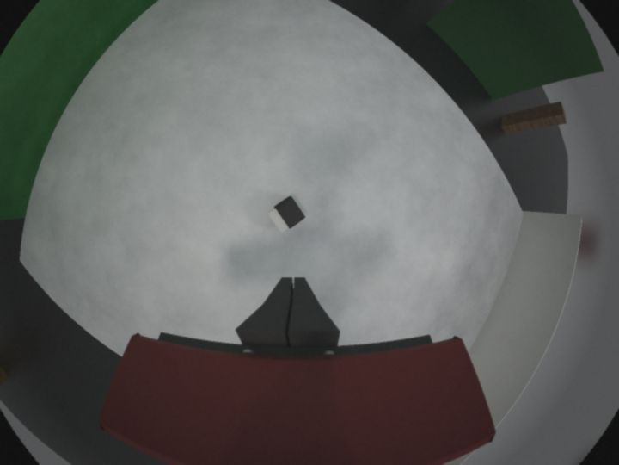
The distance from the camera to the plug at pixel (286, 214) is 212 mm.
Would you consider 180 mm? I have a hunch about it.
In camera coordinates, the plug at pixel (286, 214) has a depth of 212 mm.
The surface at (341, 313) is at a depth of 260 mm.
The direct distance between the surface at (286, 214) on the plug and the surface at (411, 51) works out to 1436 mm.
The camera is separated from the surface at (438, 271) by 298 mm.
